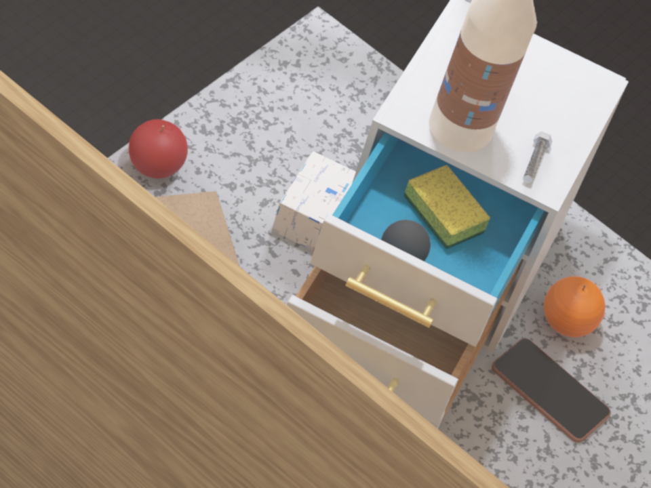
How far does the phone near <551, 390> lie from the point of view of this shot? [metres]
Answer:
2.63 metres
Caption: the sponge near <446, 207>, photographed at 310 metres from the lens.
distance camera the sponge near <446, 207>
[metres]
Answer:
About 2.48 metres, going by the photo. Is 310 metres a typo?
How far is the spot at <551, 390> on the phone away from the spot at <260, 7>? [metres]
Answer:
1.75 metres
